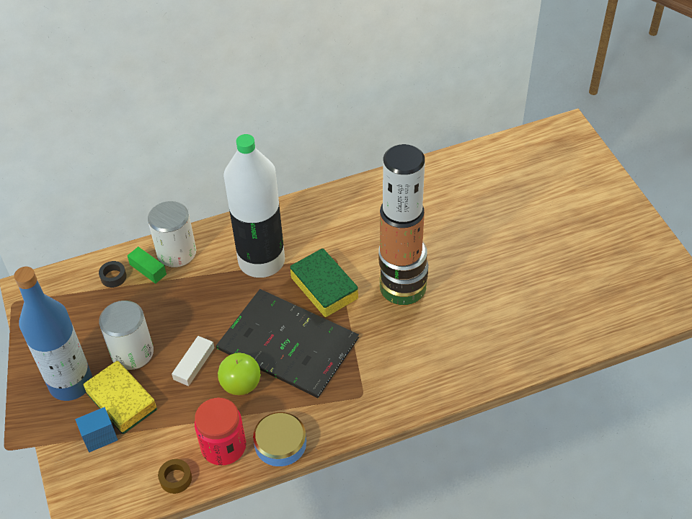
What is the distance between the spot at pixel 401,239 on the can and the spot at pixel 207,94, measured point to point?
About 0.58 meters.
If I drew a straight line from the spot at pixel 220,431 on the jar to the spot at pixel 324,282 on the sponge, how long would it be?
Around 0.38 meters, point to point.
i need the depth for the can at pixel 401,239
The can at pixel 401,239 sits about 1.73 meters away.
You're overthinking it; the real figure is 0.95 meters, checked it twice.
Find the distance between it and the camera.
You said it's 0.95 meters.
